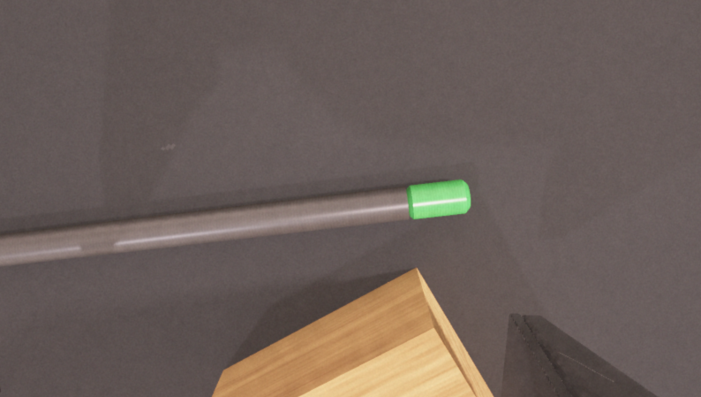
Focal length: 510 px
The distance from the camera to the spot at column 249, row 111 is 10.8 cm.
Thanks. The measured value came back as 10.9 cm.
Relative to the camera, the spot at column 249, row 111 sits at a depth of 10.9 cm.
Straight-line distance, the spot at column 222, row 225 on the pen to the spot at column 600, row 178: 8.2 cm.
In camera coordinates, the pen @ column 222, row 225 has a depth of 10.8 cm.
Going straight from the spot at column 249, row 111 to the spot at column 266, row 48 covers 1.4 cm.
